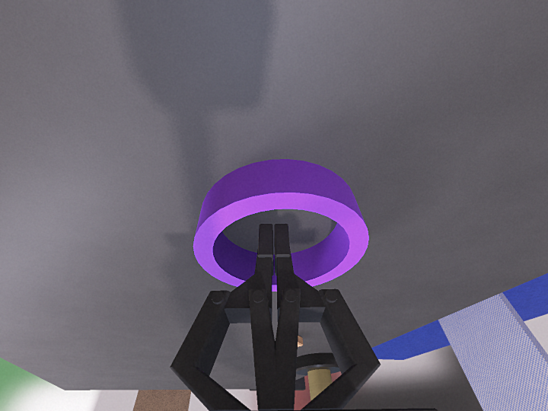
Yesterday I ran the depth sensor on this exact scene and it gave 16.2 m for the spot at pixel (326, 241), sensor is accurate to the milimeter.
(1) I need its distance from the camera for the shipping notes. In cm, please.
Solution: I think there's been a mix-up: it looks like 16.2 cm, not 16.2 m.
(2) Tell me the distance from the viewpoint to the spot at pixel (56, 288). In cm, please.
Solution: 20.1 cm
